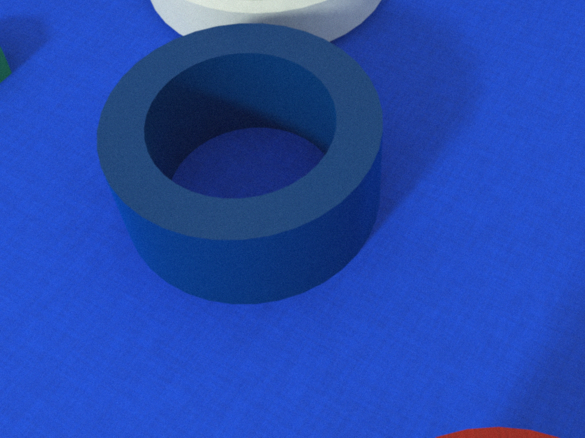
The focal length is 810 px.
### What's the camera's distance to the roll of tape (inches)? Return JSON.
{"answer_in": 14.2}

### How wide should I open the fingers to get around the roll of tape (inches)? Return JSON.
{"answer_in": 4.2}

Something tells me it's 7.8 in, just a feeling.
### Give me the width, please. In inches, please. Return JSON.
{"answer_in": 4.2}

